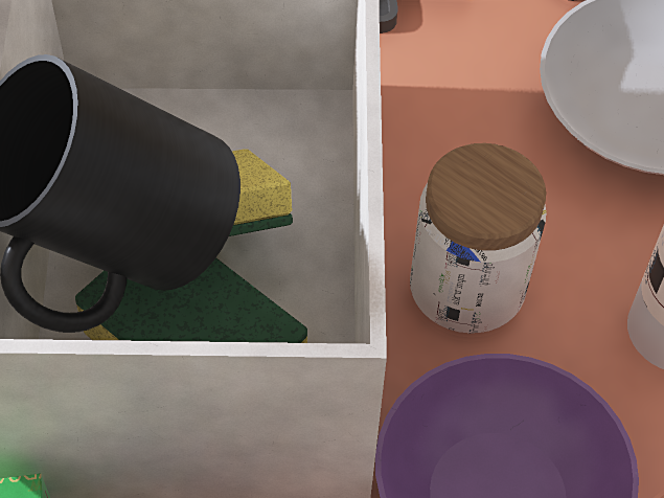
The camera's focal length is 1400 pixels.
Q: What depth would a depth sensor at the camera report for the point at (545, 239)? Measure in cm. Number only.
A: 86
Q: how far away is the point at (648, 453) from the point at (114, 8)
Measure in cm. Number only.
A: 41
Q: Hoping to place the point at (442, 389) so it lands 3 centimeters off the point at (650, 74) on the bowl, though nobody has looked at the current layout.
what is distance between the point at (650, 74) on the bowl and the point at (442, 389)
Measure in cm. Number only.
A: 29
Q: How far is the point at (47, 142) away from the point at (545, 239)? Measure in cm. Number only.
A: 32
